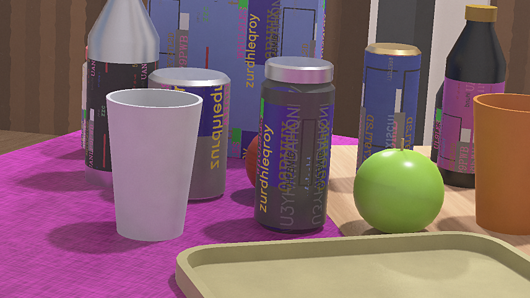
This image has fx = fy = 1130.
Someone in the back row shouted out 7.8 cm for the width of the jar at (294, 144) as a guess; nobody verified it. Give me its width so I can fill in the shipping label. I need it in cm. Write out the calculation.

Distance ≈ 92.3 cm
Edge pixels: (257, 143), (330, 147)
Size in the image = √((330 - 257)² + (147 - 143)²) = 73 px
Physical size = distance × size in the image / focal length = 92.3 × 73 / 1130 = 6.0 cm
